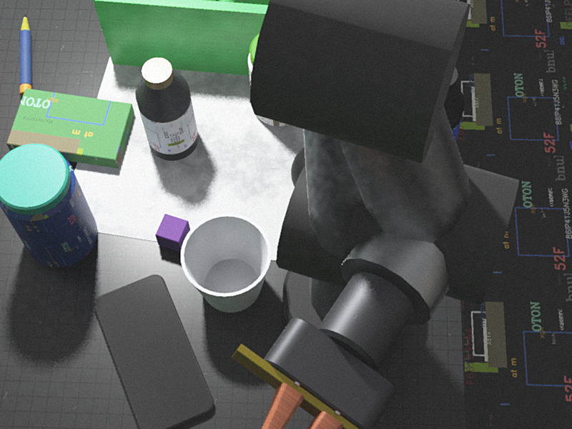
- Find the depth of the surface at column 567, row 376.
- 197.4cm
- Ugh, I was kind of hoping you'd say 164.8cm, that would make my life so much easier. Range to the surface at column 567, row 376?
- 197.4cm
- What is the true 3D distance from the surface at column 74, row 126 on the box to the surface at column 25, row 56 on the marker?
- 12.1cm
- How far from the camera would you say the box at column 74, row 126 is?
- 112.4cm
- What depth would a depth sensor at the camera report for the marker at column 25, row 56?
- 117.6cm
